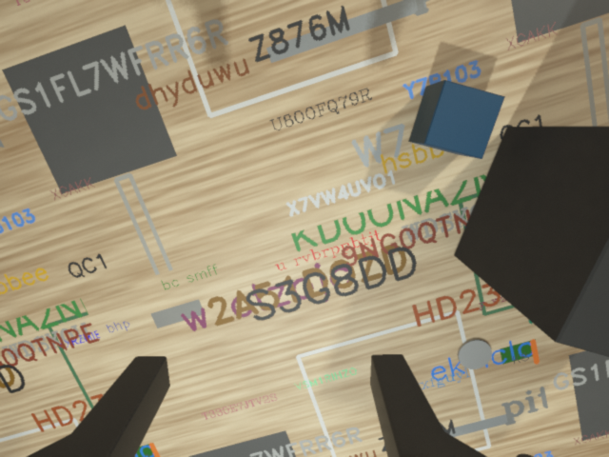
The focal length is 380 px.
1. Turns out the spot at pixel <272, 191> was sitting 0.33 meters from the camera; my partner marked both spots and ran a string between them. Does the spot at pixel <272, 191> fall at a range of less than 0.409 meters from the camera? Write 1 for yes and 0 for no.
1
